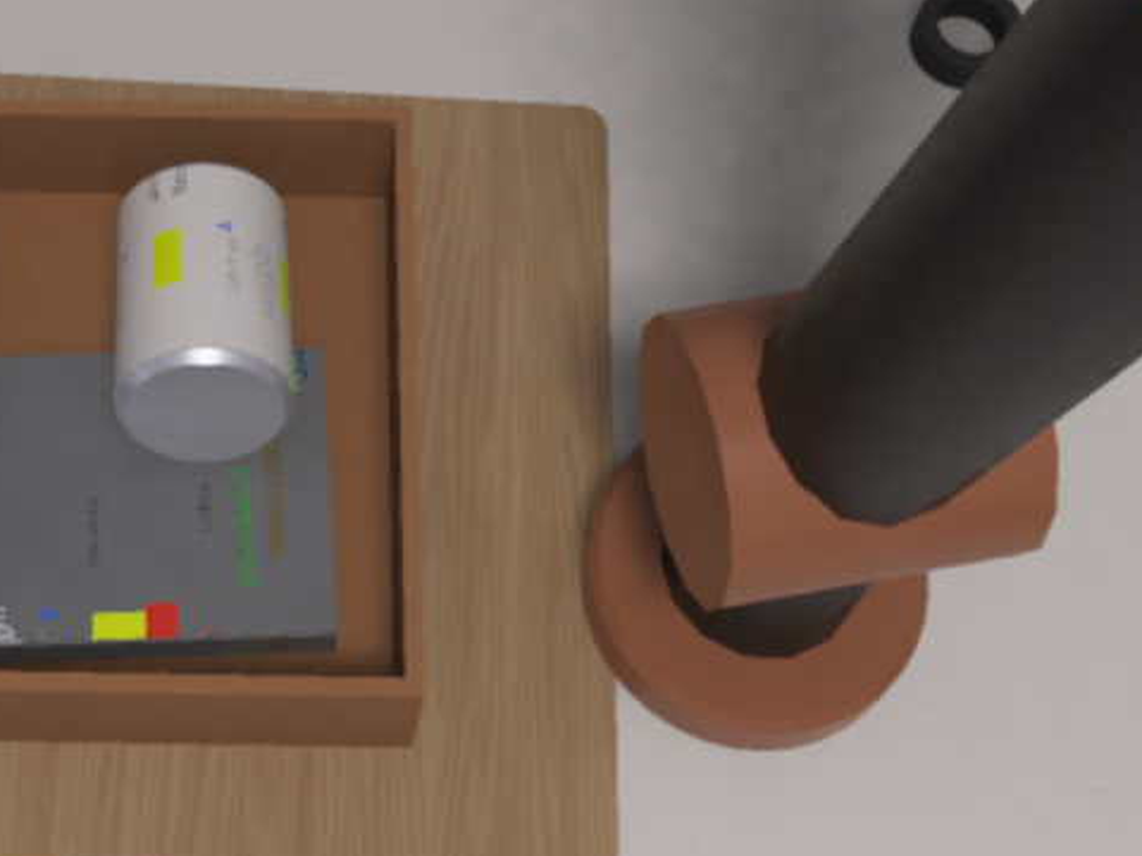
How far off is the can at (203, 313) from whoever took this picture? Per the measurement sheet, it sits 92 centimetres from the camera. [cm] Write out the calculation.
Distance = 92.0 cm (your figure)
Answer: 92.0 cm
